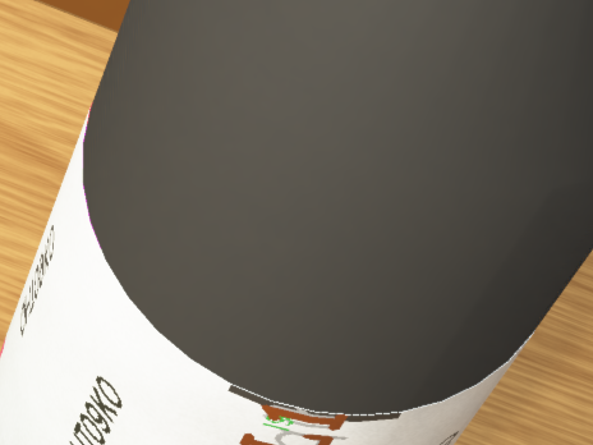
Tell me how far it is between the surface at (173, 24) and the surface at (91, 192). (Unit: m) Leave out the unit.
0.06
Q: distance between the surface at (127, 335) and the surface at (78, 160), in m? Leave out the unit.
0.032
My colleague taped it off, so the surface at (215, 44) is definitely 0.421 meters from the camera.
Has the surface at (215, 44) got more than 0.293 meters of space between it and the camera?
yes
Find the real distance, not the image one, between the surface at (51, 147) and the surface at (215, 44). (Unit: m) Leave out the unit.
0.258
